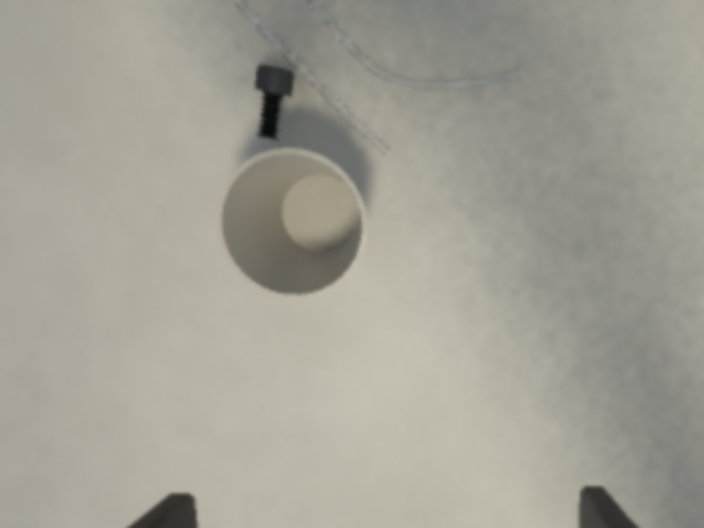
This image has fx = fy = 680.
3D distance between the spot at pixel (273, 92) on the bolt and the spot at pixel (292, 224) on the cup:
3.5 inches.
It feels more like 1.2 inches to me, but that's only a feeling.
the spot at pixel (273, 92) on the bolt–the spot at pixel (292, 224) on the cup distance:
3.5 inches.
